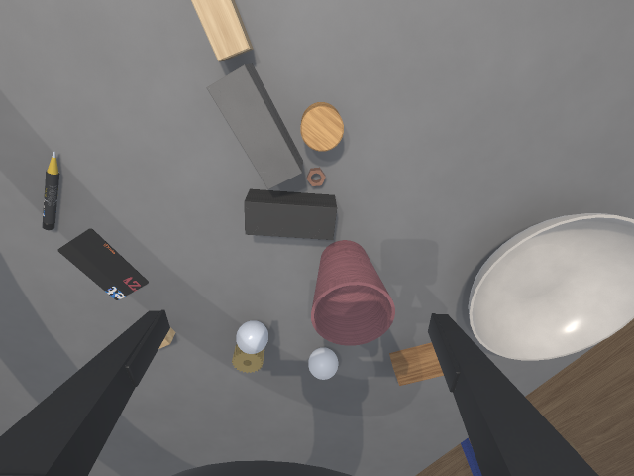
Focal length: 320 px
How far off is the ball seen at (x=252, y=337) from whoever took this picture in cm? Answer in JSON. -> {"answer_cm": 38.6}
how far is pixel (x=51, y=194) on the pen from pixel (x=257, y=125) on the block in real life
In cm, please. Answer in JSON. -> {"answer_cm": 22.5}
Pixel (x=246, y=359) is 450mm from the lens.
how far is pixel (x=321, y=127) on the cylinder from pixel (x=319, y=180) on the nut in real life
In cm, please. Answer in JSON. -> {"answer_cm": 6.6}
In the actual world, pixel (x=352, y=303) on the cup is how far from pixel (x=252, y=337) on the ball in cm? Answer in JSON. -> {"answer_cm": 13.9}
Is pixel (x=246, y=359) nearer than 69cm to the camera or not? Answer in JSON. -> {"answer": true}
